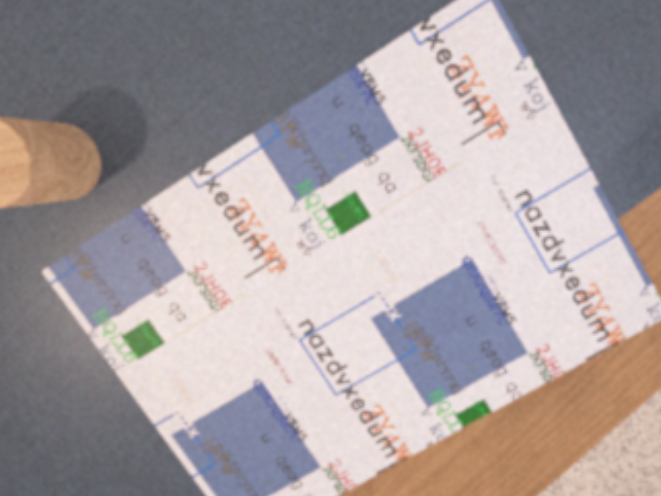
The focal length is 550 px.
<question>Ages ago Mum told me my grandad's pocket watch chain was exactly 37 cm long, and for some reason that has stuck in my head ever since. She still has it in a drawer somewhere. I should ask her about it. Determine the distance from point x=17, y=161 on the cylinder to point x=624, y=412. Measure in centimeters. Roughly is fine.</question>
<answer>About 35 cm, straight-line.</answer>
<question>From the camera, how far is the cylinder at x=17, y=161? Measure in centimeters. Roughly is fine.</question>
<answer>Somewhere near 27 cm.</answer>
